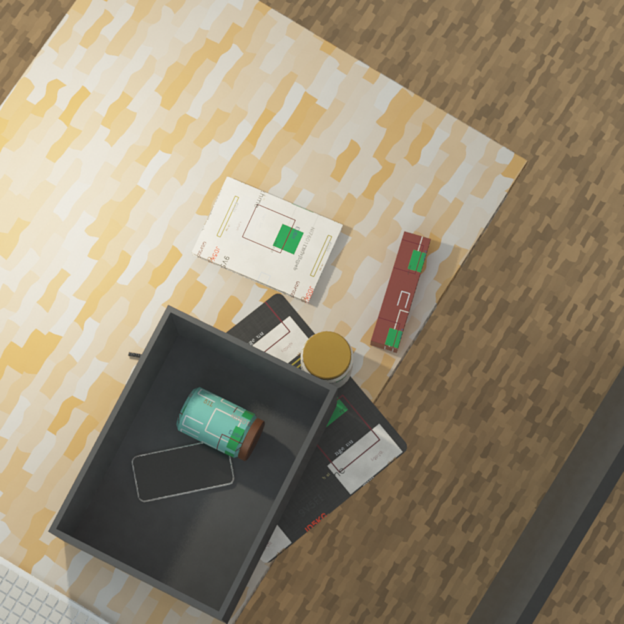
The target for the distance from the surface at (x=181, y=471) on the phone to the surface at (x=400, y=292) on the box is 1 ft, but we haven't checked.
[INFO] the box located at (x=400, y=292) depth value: 9.2 ft.
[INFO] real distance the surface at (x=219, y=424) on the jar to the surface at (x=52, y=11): 4.8 ft.
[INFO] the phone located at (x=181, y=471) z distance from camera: 9.1 ft.
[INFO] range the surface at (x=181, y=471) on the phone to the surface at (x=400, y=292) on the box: 1.5 ft.
